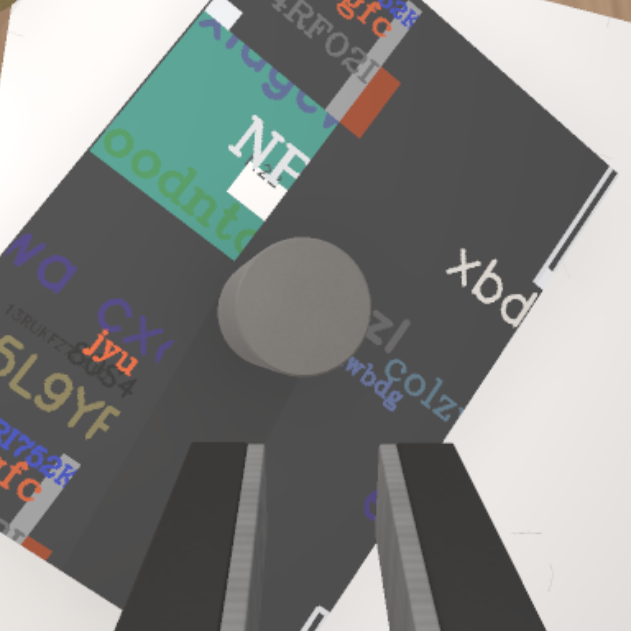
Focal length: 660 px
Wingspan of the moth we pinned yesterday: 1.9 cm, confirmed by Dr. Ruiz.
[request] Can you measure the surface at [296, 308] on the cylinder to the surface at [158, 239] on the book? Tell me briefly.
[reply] Around 6.6 cm.
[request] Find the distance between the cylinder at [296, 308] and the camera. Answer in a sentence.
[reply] The cylinder at [296, 308] sits about 17.5 cm away.
